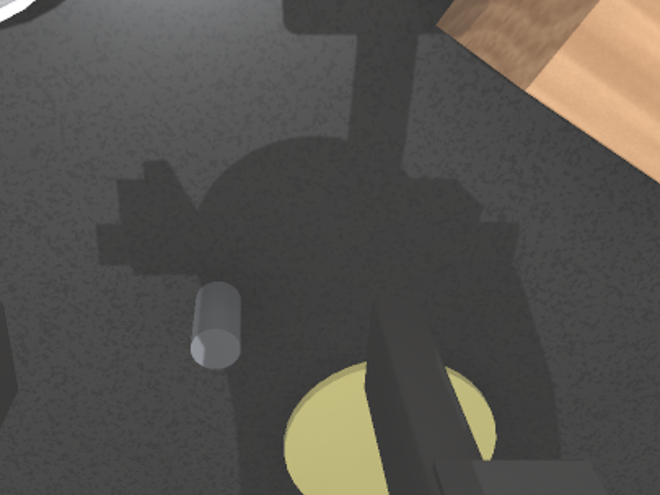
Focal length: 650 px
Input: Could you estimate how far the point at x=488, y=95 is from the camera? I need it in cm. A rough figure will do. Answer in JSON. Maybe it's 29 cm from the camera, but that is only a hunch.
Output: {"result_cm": 22}
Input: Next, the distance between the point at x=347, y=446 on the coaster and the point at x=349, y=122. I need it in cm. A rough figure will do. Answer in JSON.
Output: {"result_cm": 15}
